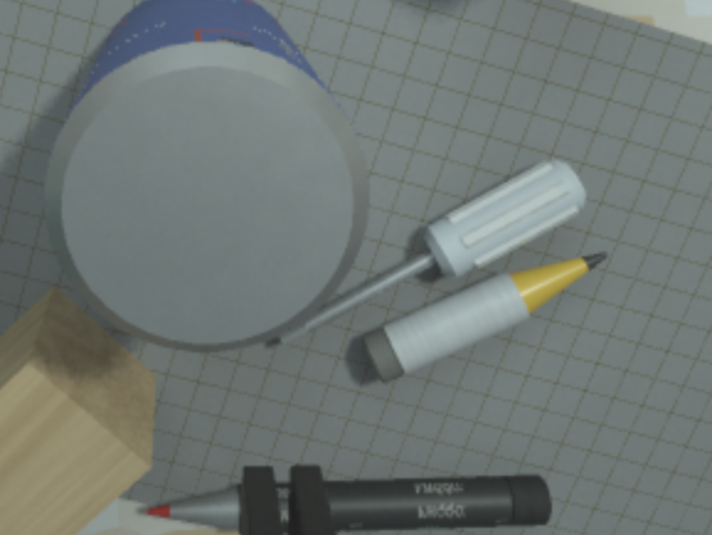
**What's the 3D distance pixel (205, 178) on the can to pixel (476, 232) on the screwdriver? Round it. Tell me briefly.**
roughly 14 cm

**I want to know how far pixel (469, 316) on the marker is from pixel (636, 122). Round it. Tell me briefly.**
Around 8 cm, point to point.

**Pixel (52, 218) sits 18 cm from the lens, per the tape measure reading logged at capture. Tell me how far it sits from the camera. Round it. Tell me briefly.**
It's 18 cm away.

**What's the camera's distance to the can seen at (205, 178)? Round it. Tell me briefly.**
It's 18 cm away.

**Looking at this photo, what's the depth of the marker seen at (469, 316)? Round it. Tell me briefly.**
32 cm.

